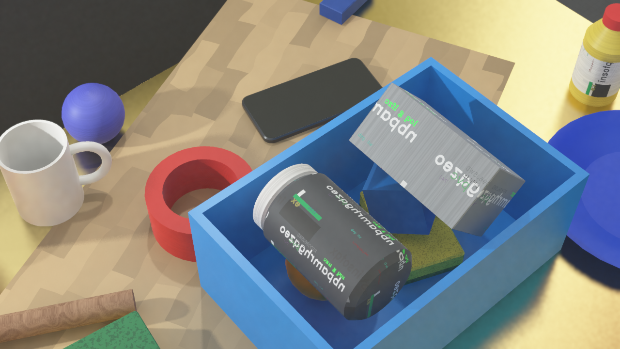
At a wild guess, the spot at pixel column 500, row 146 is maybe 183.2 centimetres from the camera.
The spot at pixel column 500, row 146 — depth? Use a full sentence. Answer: The scene depth at the spot at pixel column 500, row 146 is 87.8 centimetres.
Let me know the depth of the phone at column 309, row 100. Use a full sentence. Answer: The camera sees the phone at column 309, row 100 at a depth of 102.2 centimetres.
